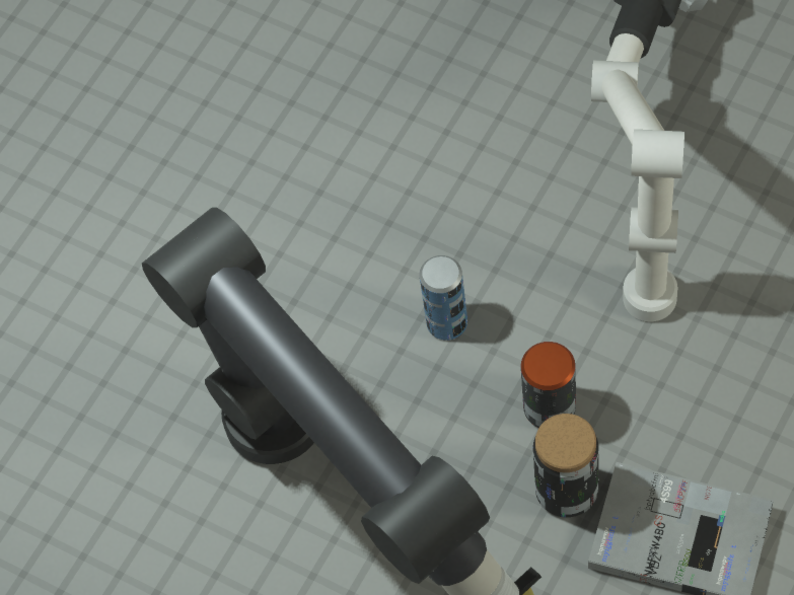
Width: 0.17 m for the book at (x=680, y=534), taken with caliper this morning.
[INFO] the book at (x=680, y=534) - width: 0.17 m
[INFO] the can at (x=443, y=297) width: 0.06 m
